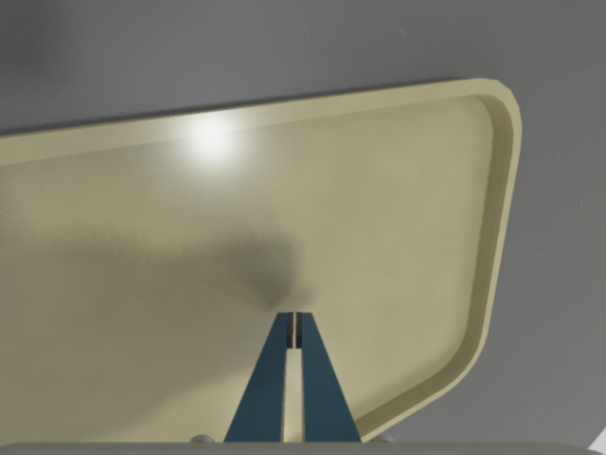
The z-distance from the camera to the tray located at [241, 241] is 12 centimetres.
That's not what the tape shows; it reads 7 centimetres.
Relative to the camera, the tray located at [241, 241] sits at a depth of 7 centimetres.
